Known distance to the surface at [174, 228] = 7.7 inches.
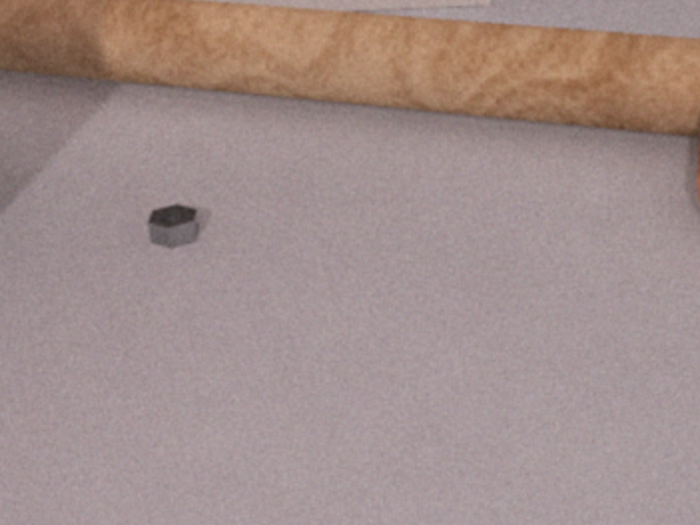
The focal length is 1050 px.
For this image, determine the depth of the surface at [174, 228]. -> 7.7 inches
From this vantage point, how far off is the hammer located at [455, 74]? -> 9.2 inches
